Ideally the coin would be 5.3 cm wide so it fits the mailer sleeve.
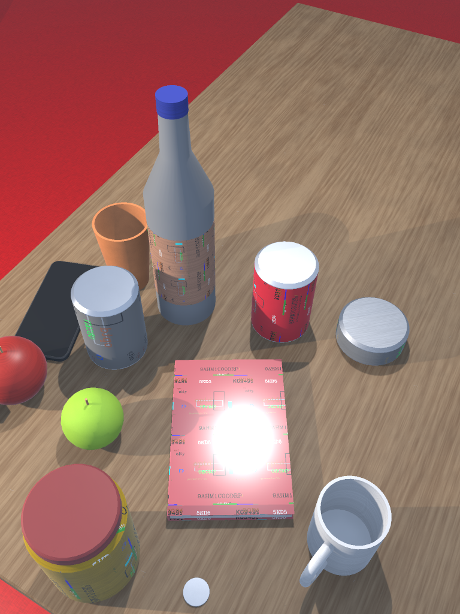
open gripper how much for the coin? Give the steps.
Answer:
Distance from the camera: about 55.5 cm
Endpoints: (183, 592), (209, 592)
Apparent span = 209 - 183 = 26 px
Focal length: about 590 px
True span = distance from the camera * apparent span / focal length = 55.5 * 26 / 590 = 2.4 cm
